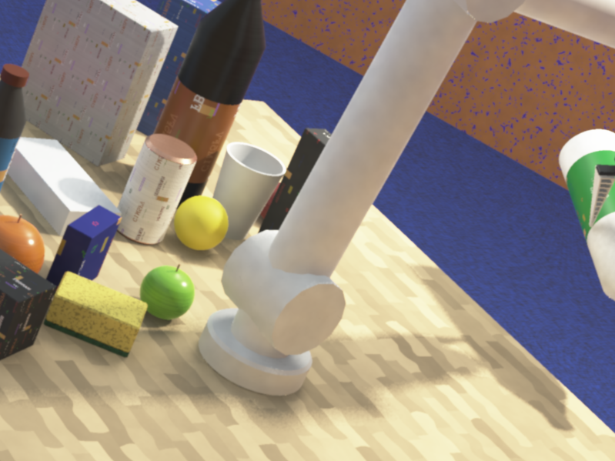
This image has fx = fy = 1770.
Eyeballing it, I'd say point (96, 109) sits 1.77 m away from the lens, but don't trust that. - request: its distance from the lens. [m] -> 2.26
